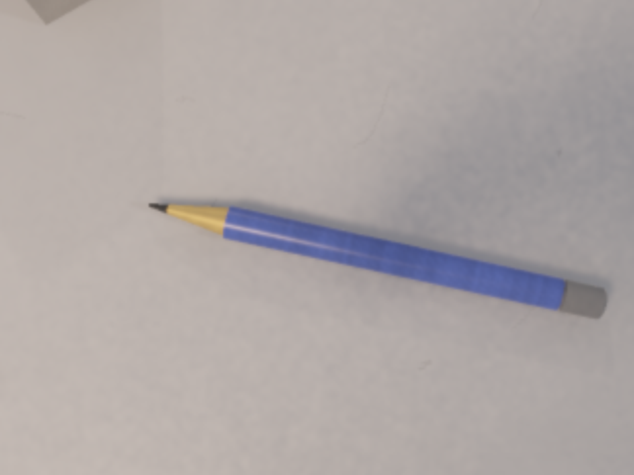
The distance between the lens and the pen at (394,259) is 245 mm.
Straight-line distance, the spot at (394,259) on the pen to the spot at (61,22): 118 mm.
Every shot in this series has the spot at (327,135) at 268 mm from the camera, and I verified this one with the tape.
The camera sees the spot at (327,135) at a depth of 268 mm.
